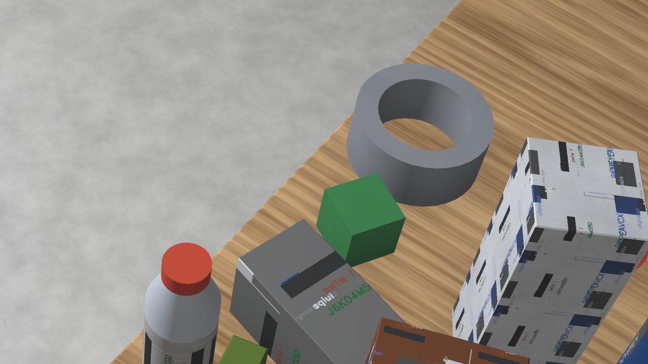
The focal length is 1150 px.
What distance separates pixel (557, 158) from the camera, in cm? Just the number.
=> 69.2
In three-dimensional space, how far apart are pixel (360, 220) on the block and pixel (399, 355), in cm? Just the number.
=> 22.1
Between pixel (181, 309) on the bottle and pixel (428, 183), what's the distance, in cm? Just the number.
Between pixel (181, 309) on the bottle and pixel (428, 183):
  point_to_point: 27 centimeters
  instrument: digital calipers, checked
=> 27
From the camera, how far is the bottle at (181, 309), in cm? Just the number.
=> 70.8
